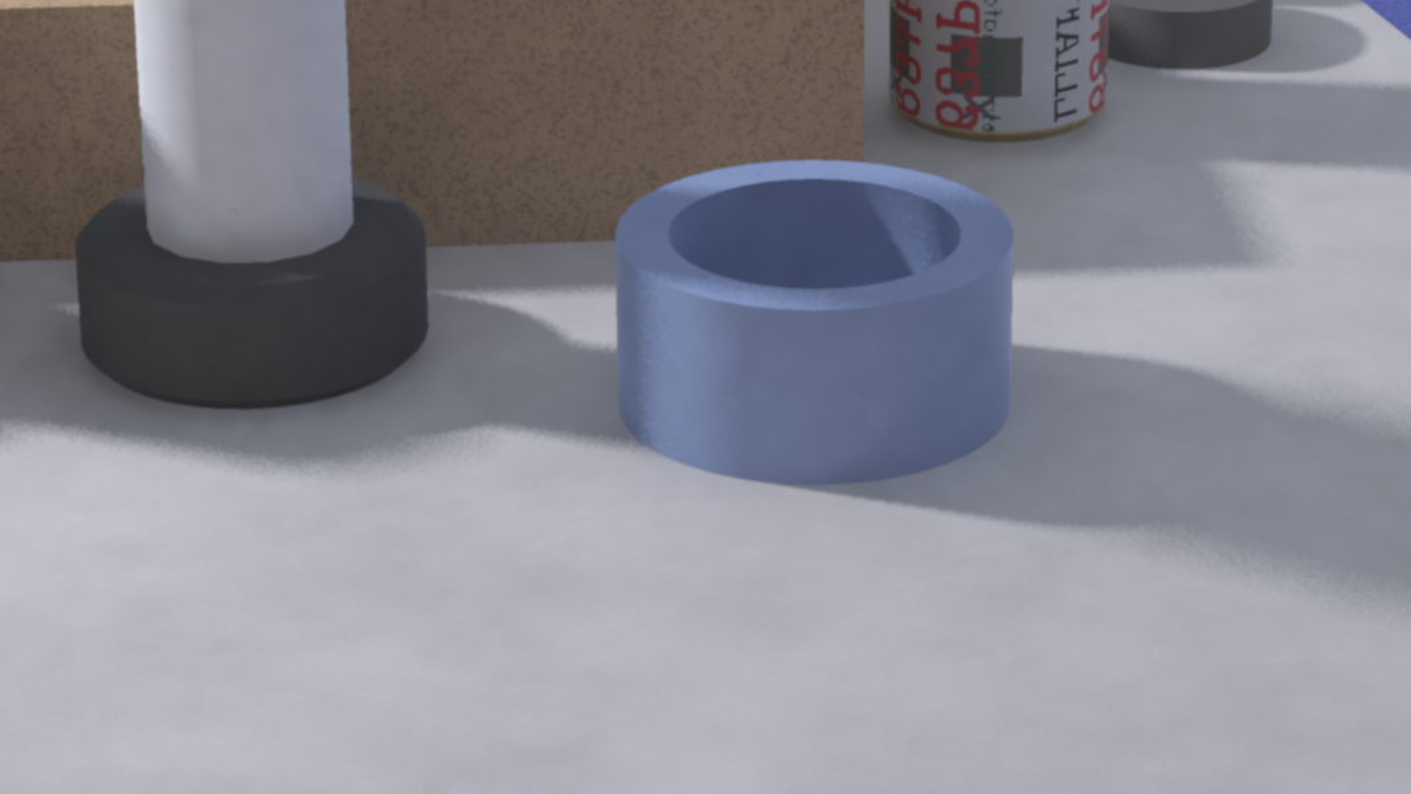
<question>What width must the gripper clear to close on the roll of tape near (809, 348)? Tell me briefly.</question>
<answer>Around 0.1 meters, I'd say.</answer>
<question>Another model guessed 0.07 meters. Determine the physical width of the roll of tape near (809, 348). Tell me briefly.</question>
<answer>Maybe 0.1 meters.</answer>
